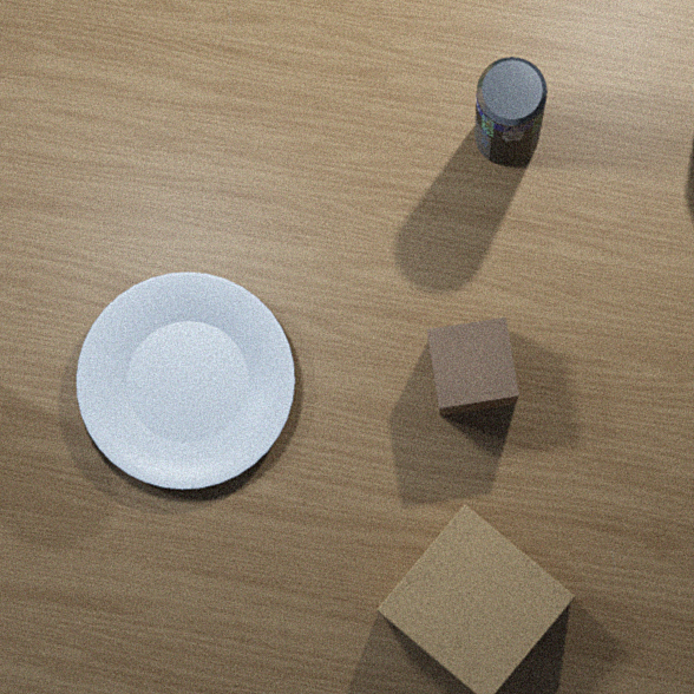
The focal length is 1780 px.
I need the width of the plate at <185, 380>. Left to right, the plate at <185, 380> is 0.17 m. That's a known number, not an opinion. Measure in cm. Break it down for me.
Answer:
Actual span = 17.0 cm (your figure)
There's nothing to calculate: the width is 17.0 cm.
